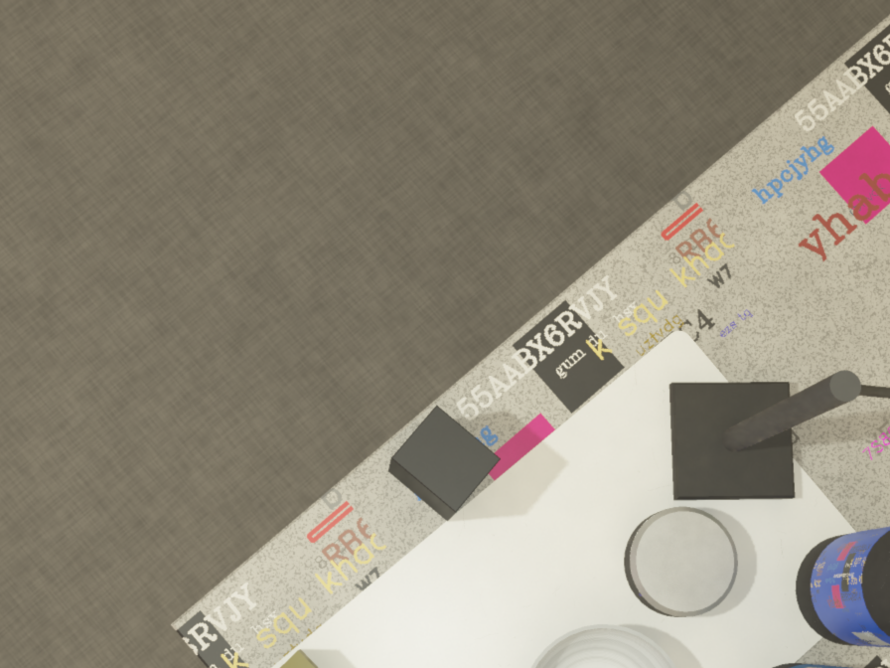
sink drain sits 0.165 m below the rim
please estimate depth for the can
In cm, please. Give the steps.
Actual size ≈ 8.8 cm
Opposite edges: (624, 562), (737, 562)
Apparent size = 737 - 624 = 113 px
Focal length ≈ 1460 px
Distance from the camera = focal length × actual size / apparent size = 1460 × 8.8 / 113 = 113.7 cm
